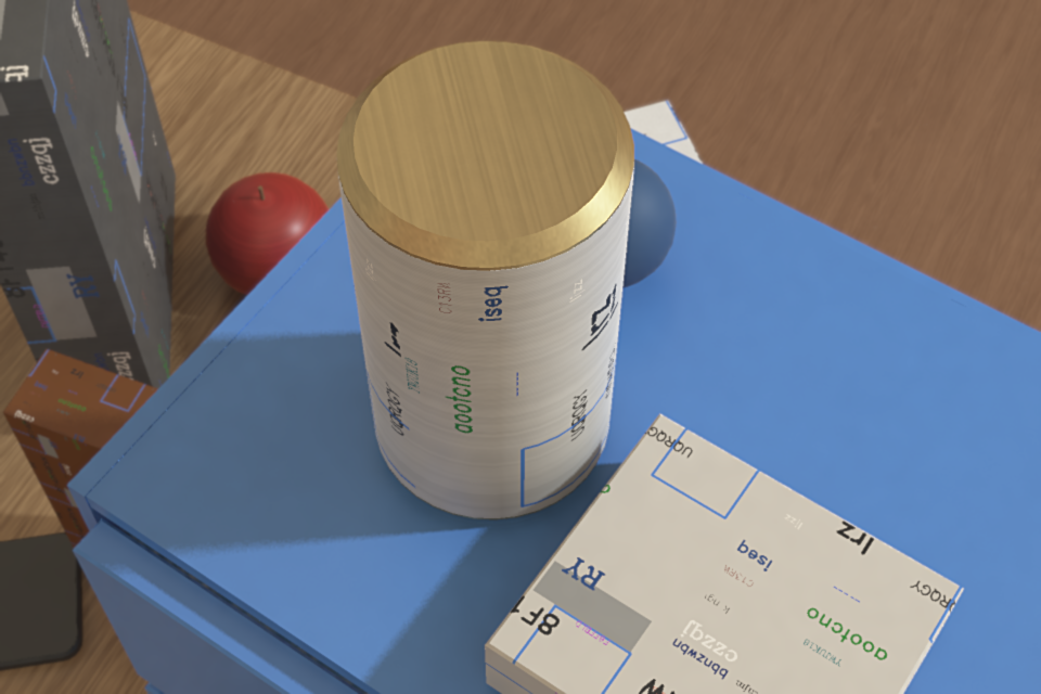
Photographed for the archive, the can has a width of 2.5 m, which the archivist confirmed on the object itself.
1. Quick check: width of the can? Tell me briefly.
Roughly 2.5 in. The 2.5 m figure must have the wrong number or unit.
